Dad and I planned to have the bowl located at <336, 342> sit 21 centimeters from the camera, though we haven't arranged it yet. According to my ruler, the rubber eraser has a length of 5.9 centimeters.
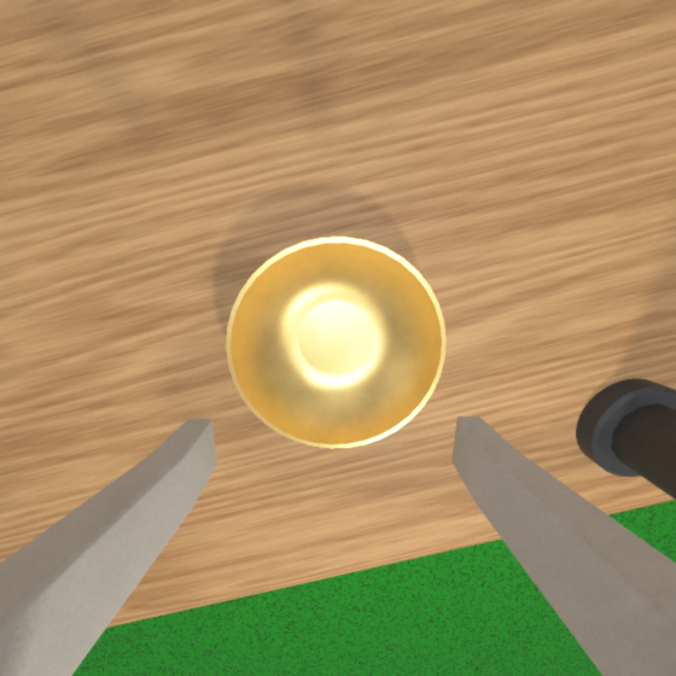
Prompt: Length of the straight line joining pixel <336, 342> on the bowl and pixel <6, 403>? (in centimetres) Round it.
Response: 28 centimeters

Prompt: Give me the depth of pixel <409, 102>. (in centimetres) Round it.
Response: 20 centimeters

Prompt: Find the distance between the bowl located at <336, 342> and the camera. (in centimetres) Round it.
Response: 24 centimeters

